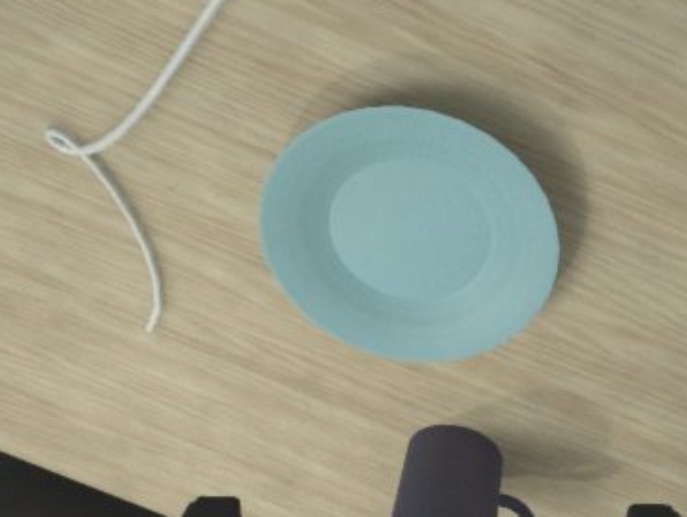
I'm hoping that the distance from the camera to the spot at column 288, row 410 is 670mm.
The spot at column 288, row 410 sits 487mm from the camera.
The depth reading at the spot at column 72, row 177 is 402mm.
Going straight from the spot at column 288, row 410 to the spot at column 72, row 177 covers 230mm.
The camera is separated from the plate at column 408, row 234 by 353mm.
